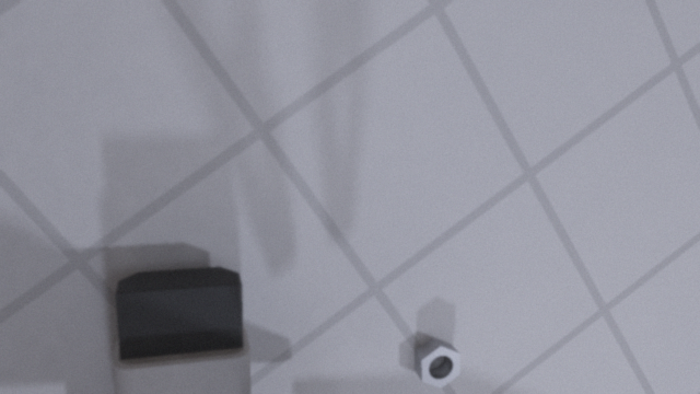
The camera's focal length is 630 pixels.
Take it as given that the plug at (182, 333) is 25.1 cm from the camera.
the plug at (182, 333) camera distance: 25.1 cm
